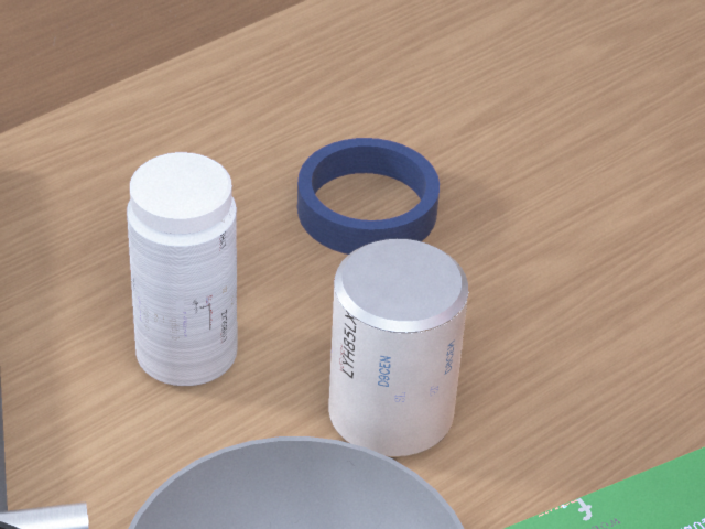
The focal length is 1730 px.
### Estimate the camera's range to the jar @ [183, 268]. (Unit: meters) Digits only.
0.962

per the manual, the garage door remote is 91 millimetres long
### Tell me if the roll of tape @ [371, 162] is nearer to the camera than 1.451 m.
yes

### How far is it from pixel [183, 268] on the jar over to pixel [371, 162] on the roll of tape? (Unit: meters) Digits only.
0.253

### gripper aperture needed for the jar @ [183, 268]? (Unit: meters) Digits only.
0.059

